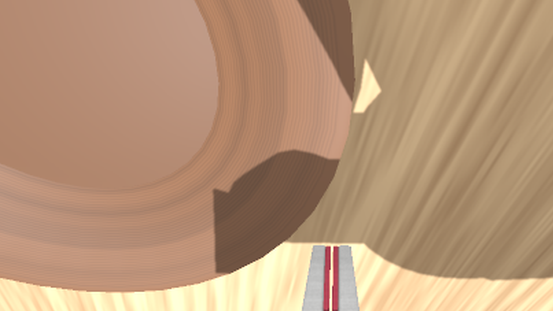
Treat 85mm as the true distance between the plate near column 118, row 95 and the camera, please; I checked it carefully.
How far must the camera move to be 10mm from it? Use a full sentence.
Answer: That comes to 75mm.
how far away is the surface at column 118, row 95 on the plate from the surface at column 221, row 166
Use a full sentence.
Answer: Between the surface at column 118, row 95 on the plate and the surface at column 221, row 166, the distance is 27mm.
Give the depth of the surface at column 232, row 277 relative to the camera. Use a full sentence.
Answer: The distance from the camera to the surface at column 232, row 277 is 127mm.
